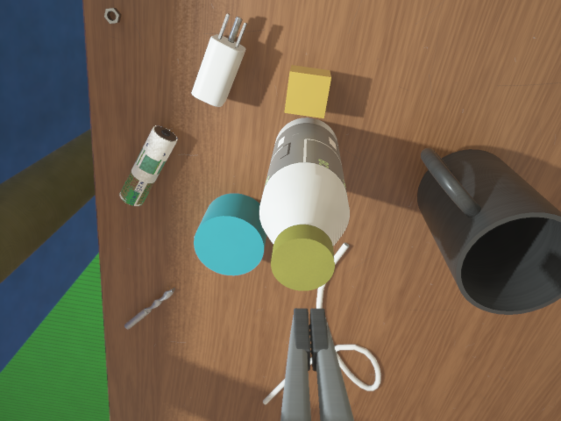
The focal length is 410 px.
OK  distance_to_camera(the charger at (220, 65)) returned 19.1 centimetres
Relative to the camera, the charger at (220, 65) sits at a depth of 19.1 centimetres.
